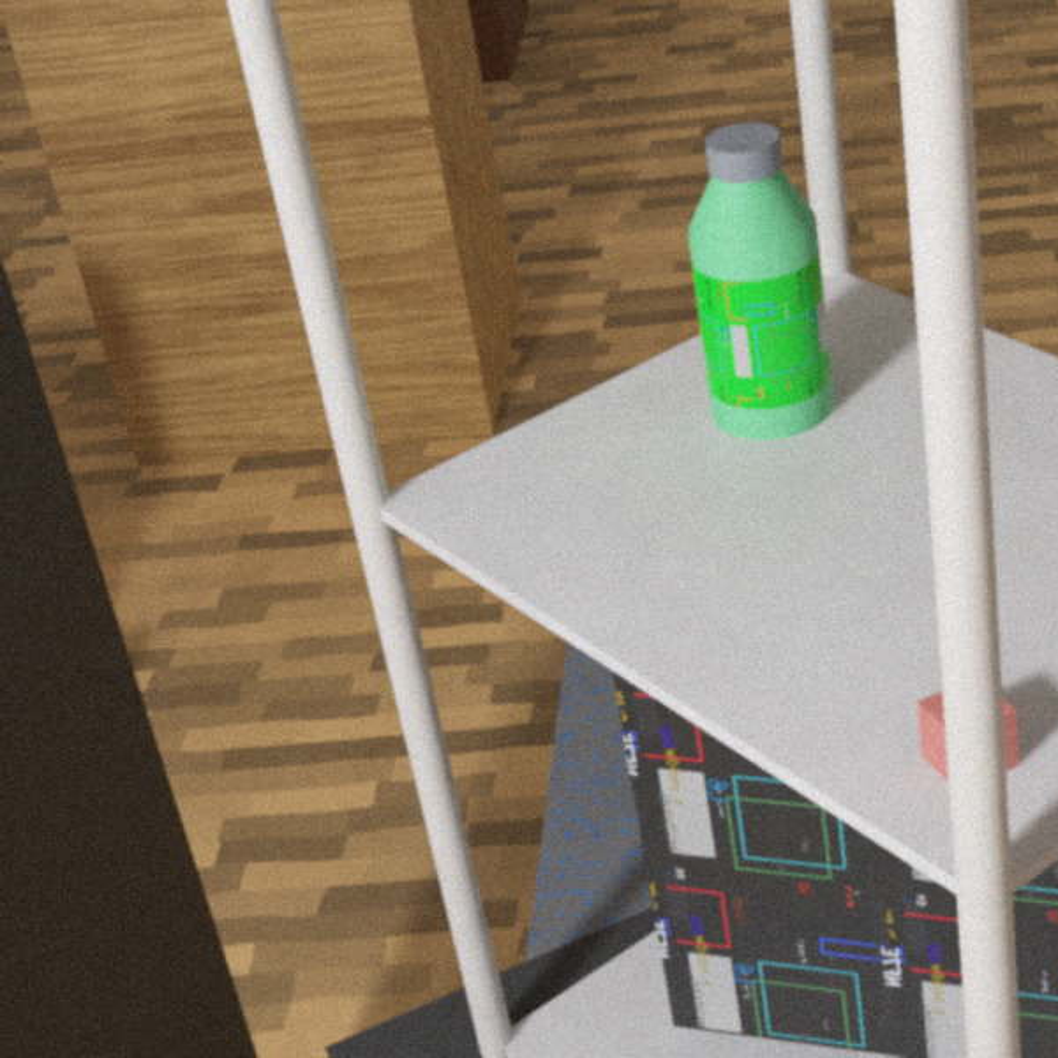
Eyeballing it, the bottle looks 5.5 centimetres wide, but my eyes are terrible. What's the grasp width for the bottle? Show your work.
Depth ≈ 89.2 cm
Edge pixels: (695, 289), (821, 273)
Size in pixels = √((821 - 695)² + (289 - 273)²) = 127 px
Focal length ≈ 2180 px
True size = depth × size in pixels / focal length = 89.2 × 127 / 2180 = 5.2 cm
